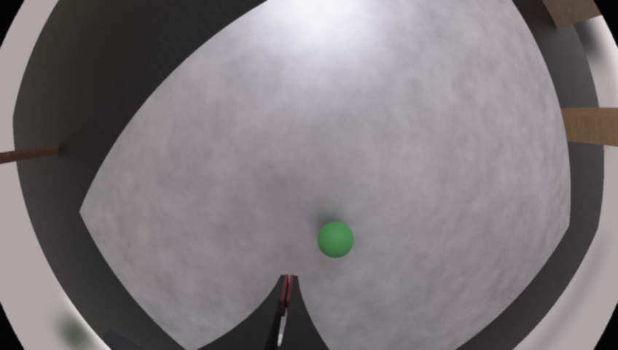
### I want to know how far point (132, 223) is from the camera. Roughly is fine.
26 centimeters

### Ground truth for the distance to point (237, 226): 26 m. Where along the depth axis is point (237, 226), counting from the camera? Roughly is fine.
About 26 centimeters, going by the photo. Is 26 m a typo?

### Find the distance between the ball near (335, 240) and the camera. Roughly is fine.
22 centimeters

